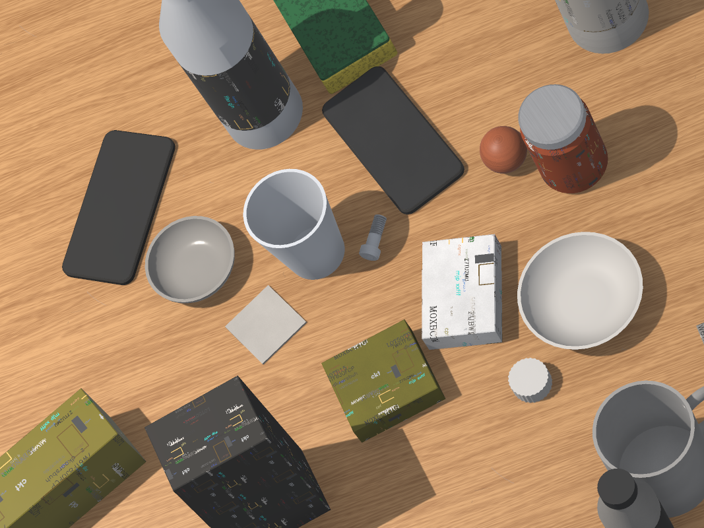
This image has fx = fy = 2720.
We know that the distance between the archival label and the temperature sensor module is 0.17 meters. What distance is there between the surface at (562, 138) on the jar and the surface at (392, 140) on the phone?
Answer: 0.21 meters
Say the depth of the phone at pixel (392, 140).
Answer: 2.5 meters
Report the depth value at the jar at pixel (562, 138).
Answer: 2.34 meters
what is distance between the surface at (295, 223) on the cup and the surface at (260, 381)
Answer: 0.15 meters
